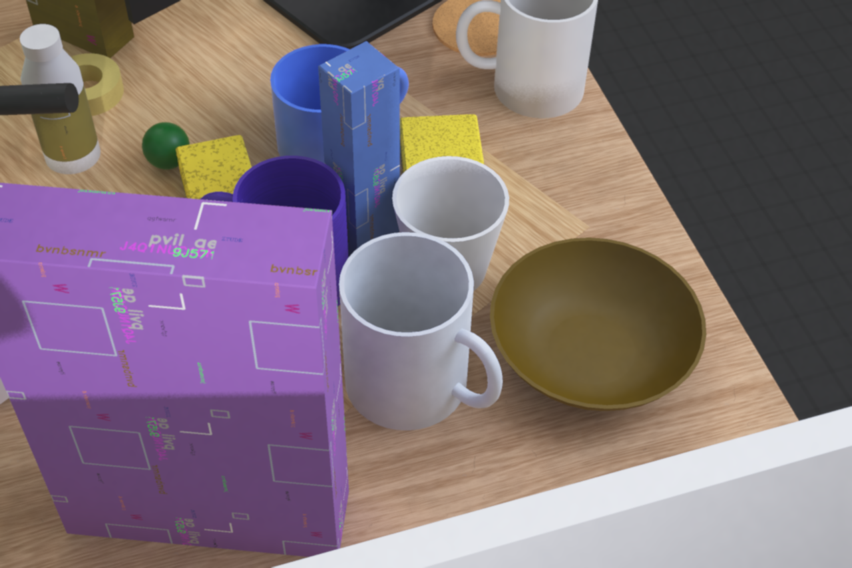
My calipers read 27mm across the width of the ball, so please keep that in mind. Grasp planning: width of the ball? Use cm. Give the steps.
Physical size = 2.7 cm (given)
No estimate is needed, so the answer is 2.7 cm.
